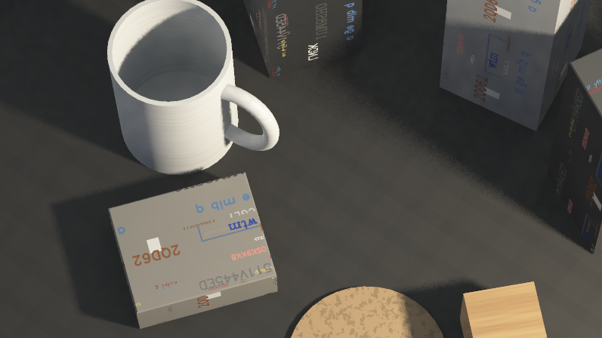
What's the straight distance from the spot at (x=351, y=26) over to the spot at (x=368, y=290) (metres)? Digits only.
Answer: 0.17
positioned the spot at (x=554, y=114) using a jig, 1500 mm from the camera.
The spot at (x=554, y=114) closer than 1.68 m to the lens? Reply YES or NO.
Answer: YES
